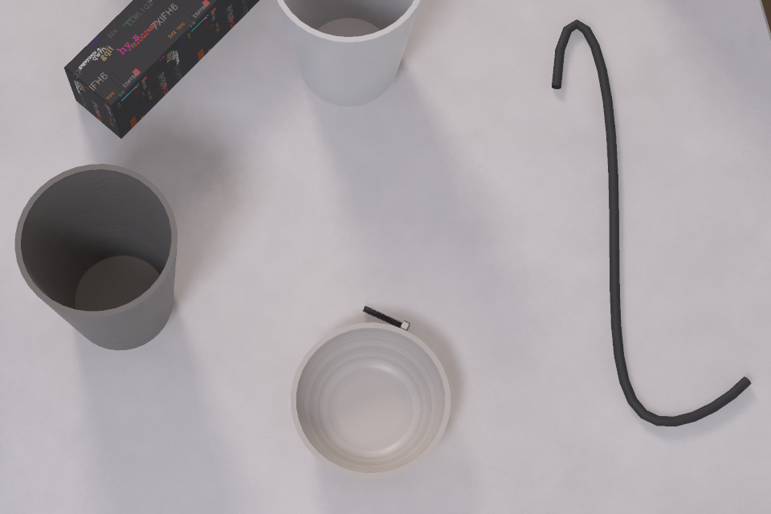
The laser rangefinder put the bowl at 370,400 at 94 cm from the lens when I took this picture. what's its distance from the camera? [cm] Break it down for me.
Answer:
Depth = 94.0 cm (as stated)
There's nothing to calculate: the depth is 94.0 cm.
